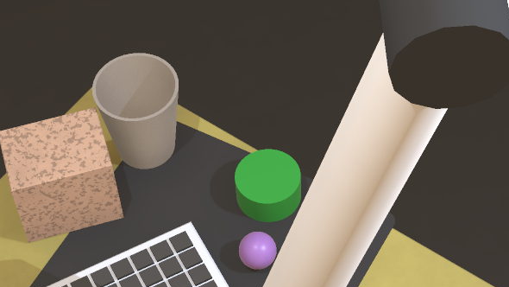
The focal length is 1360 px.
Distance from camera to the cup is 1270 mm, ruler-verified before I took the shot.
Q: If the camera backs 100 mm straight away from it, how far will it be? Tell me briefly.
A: It works out to 1370 mm.
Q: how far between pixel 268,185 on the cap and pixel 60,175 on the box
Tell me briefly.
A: Straight line: 185 mm.
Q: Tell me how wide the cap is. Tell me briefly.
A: 58 mm wide.
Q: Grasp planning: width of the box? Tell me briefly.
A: 87 mm
